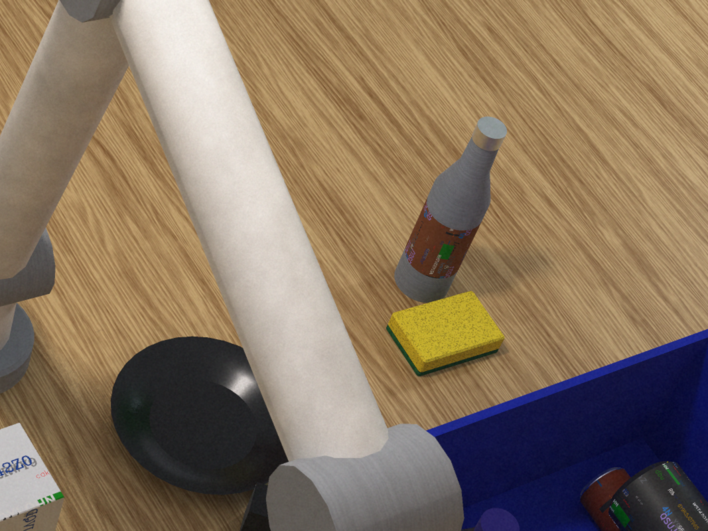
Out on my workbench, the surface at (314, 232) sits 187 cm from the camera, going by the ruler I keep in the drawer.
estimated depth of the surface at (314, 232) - 187 cm.
